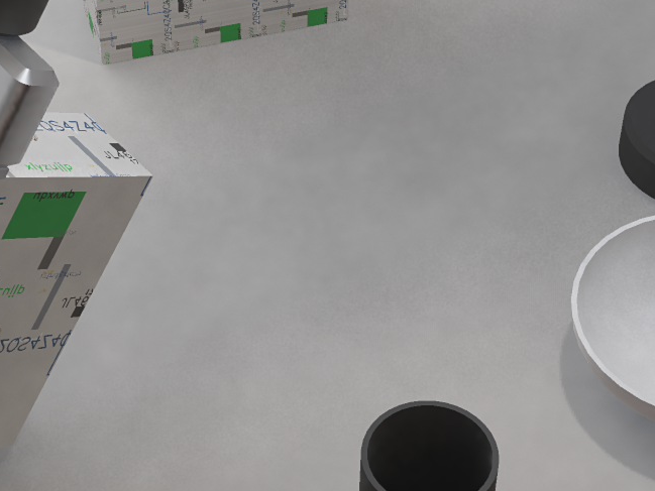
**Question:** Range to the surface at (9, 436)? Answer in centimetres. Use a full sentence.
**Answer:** Measured from the camera, the surface at (9, 436) is 104.4 cm away.

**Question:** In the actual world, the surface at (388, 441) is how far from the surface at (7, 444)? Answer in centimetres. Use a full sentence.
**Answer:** Measured point to point, the surface at (388, 441) and the surface at (7, 444) are 21.4 cm apart.

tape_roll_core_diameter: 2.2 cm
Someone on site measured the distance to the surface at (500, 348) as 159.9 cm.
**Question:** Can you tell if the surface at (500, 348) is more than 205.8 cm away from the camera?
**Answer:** No.

